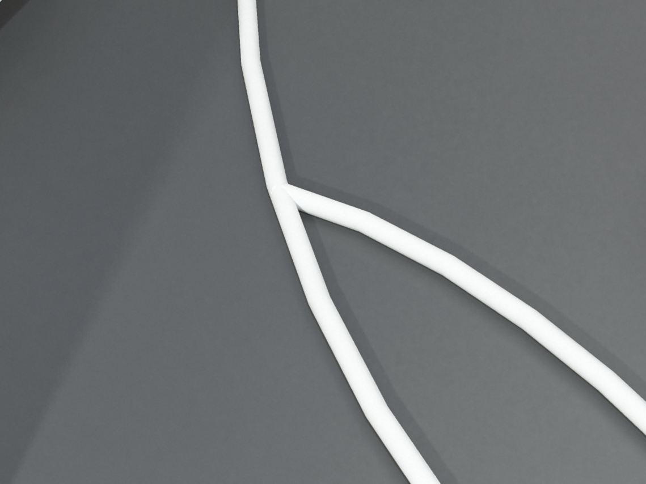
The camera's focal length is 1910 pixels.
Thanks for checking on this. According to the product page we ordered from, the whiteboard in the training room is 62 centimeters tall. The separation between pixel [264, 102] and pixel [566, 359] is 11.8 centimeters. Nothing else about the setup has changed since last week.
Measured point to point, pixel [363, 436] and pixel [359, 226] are 6.5 centimeters apart.
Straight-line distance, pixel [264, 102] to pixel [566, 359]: 11.8 centimeters.
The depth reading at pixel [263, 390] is 42.7 centimeters.
